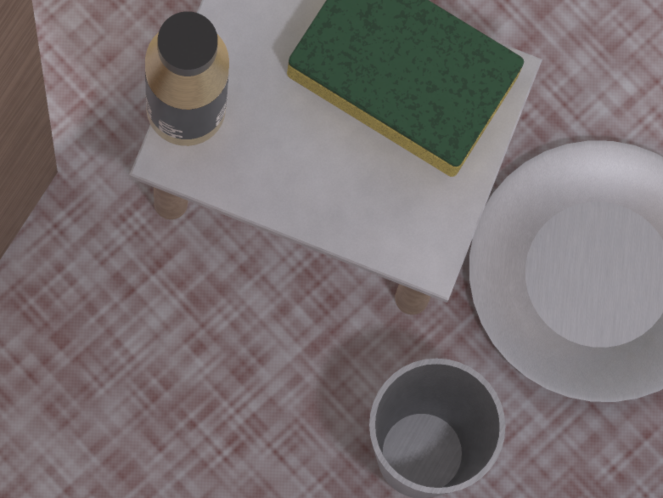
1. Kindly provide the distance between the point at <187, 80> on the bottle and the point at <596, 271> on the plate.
Estimated: 0.32 metres.
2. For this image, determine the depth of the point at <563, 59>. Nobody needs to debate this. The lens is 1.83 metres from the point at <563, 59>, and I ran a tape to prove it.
You said it's 1.83 metres.
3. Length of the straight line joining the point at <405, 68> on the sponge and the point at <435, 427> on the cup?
0.22 metres
